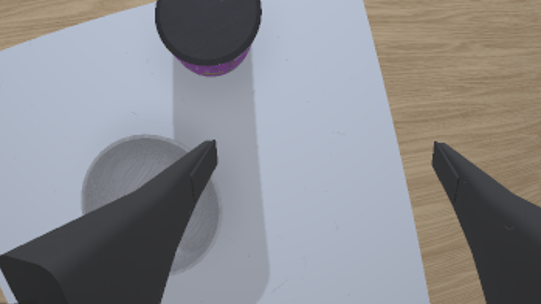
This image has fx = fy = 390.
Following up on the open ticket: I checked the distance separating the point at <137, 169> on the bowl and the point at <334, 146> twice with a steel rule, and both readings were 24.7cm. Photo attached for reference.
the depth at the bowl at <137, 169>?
46.4cm
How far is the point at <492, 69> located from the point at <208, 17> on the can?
43cm
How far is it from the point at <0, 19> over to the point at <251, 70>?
35.4cm
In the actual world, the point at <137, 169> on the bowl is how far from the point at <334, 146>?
24.7cm
